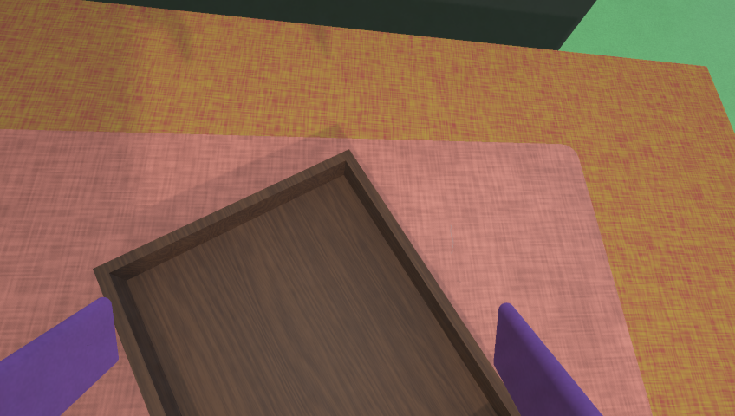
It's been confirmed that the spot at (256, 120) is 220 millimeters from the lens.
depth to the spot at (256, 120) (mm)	220
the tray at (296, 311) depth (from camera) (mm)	181
